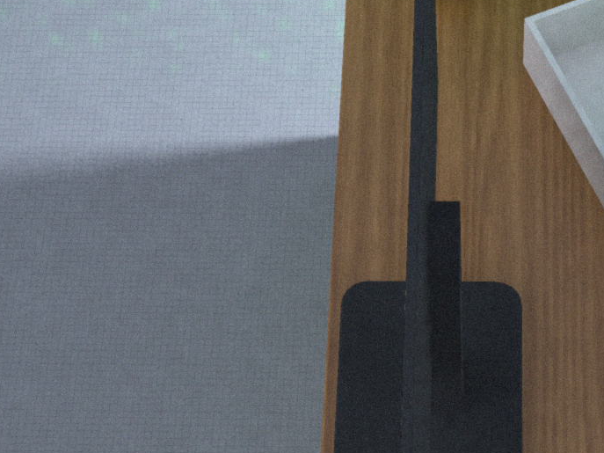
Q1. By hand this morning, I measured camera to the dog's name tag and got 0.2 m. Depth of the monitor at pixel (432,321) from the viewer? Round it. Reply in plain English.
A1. Relative to the camera, the monitor at pixel (432,321) sits at a depth of 1.8 m.

